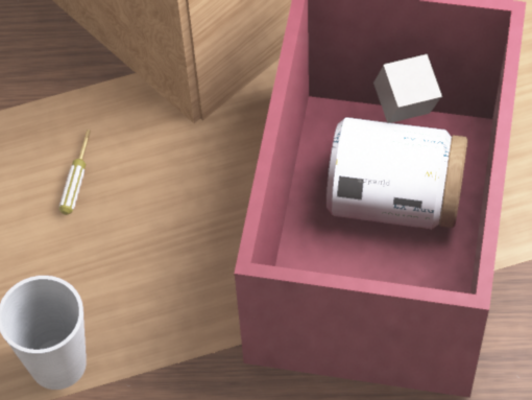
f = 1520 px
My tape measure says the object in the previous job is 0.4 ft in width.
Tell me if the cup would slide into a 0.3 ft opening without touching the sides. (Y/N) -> Y
